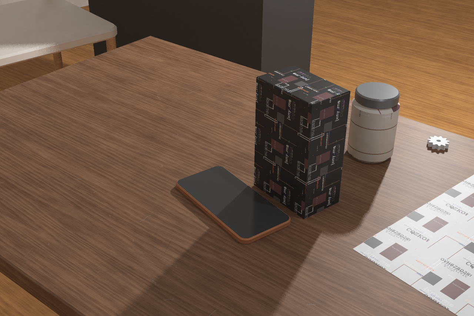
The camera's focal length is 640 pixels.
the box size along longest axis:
17.7 cm
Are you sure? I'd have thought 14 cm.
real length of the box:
17.7 cm
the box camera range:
75.8 cm
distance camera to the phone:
81.7 cm
